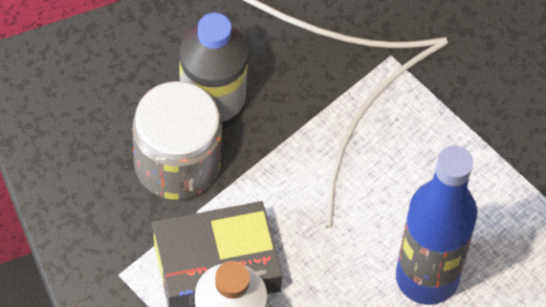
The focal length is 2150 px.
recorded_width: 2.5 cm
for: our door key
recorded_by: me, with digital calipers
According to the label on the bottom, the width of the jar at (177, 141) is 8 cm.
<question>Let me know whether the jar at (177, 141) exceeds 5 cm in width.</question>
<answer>Yes.</answer>
